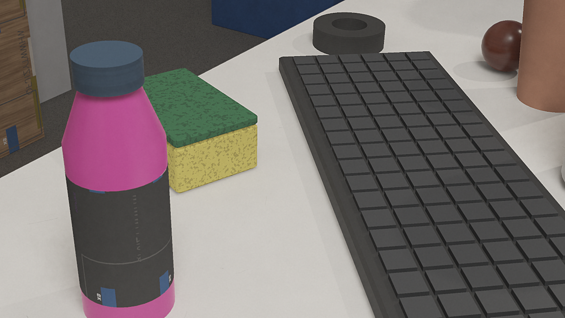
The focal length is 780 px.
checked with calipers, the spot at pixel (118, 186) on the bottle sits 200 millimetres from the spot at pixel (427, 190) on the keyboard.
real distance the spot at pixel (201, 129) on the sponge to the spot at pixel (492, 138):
194 millimetres
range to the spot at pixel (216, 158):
485 millimetres
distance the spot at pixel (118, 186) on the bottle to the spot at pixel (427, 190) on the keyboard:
200 millimetres
